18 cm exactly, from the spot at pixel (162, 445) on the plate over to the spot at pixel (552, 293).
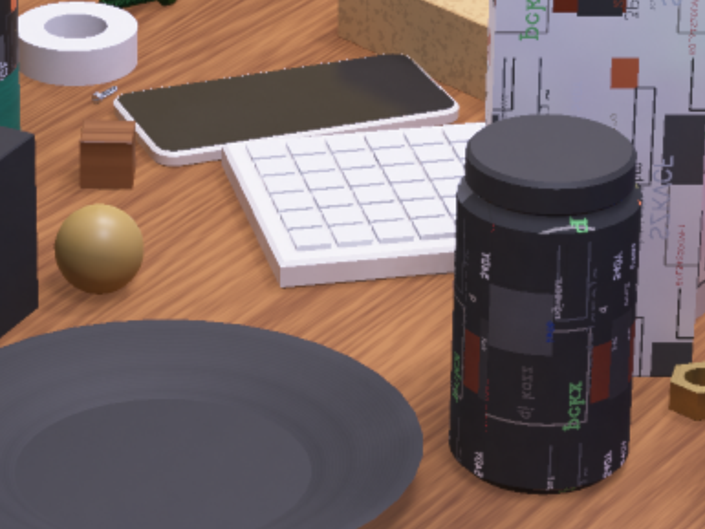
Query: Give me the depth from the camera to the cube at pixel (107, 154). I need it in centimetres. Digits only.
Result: 188
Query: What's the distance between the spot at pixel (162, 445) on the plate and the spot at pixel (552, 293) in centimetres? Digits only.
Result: 18
